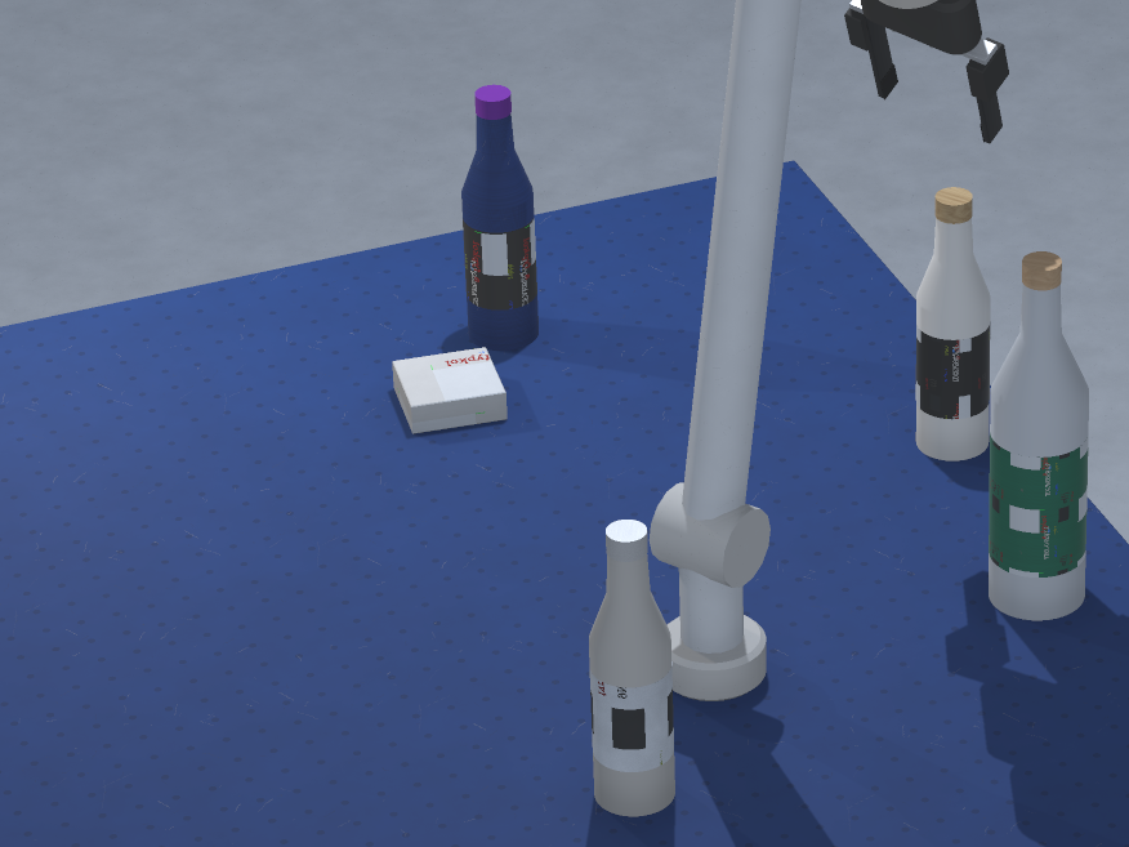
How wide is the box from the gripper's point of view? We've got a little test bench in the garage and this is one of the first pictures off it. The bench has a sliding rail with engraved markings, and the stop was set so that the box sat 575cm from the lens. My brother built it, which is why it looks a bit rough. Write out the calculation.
Depth ≈ 575.0 cm (your figure)
Edge pixels: (399, 398), (500, 382)
Apparent size = √((500 - 399)² + (398 - 382)²) = 102 px
Focal length ≈ 5160 px
Physical size = depth × apparent size / focal length = 575.0 × 102 / 5160 = 11.4 cm
